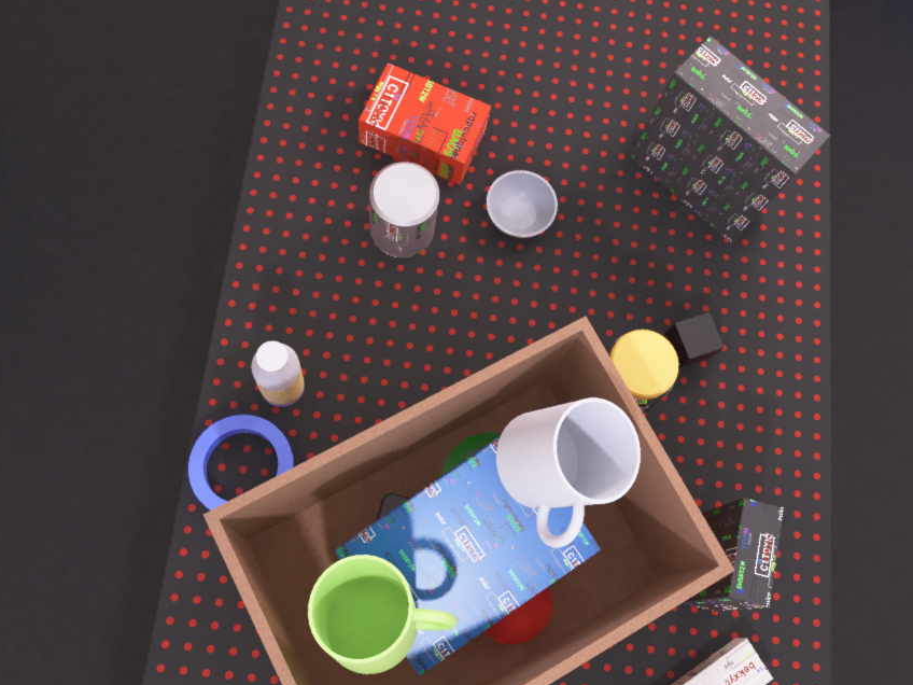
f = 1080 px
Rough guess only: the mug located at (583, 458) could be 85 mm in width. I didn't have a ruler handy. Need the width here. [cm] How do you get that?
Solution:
Depth ≈ 96.0 cm
Opposite edges: (515, 499), (629, 418)
Size in the image = √((629 - 515)² + (499 - 418)²) = 140 px
True size = depth · size in the image / focal length = 96.0 · 140 / 1080 = 12.4 cm
